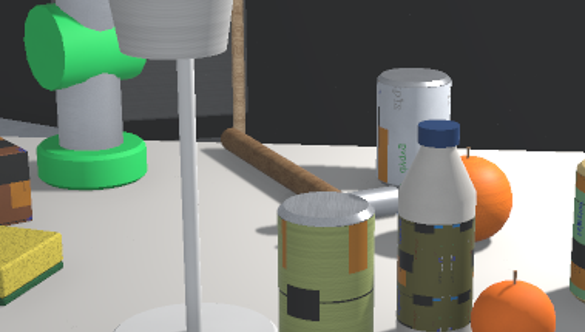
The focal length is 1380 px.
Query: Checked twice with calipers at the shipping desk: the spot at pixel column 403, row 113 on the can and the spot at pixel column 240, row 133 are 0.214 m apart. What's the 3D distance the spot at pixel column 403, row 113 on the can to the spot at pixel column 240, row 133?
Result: 0.214 m
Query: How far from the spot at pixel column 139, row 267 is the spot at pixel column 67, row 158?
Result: About 0.239 m
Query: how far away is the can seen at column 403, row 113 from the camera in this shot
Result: About 1.348 m
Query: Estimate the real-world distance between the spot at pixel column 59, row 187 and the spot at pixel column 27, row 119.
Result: About 3.875 m
